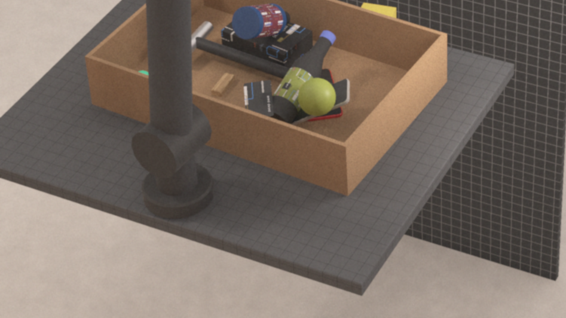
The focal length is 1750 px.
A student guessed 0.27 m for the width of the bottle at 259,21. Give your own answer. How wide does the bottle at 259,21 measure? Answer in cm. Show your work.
Distance ≈ 351.9 cm
Edge pixels: (259, 4), (262, 36)
Size in the image = sqrt((262 - 259)^2 + (36 - 4)^2) = 32 px
Physical size = distance * size in the image / focal length = 351.9 * 32 / 1750 = 6.4 cm
